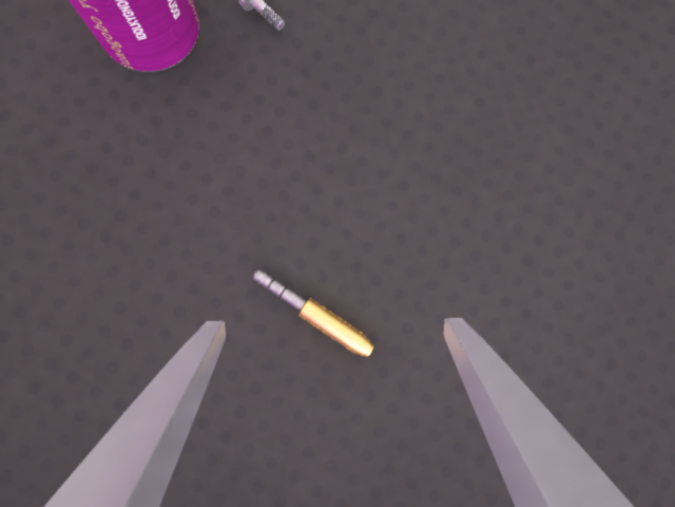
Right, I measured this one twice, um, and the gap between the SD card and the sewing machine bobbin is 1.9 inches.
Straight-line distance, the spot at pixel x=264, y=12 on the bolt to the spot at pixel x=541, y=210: 7.3 inches.
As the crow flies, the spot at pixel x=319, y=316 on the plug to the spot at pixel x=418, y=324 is 2.1 inches.
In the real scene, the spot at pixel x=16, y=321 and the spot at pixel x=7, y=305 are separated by 0.4 inches, point to point.
